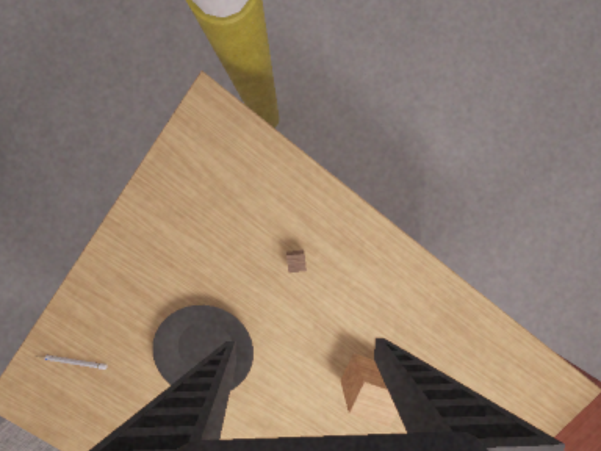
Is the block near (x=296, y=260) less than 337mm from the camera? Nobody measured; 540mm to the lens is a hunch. no
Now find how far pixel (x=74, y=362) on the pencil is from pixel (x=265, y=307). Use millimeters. approximately 290mm
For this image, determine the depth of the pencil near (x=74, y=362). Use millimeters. approximately 436mm
